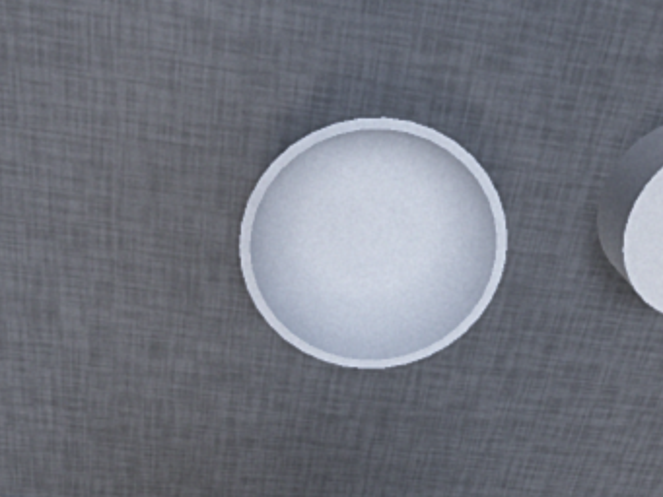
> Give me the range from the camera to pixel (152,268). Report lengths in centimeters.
26 centimeters.
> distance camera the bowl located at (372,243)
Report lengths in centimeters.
25.3 centimeters.
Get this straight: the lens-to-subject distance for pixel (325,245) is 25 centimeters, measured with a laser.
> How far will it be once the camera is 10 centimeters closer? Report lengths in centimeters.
15 centimeters.
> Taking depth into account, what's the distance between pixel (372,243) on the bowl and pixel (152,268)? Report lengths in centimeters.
7.4 centimeters.
